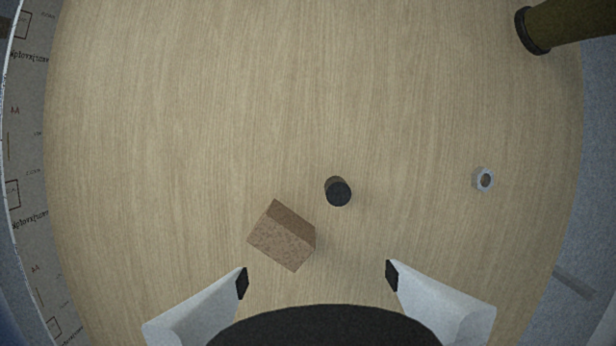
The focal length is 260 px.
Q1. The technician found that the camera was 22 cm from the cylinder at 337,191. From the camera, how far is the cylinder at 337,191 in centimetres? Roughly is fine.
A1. 22 cm.

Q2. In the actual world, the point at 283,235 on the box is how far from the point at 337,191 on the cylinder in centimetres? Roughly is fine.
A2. 6 cm.

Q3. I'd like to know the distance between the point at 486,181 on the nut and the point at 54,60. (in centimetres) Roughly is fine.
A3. 62 cm.

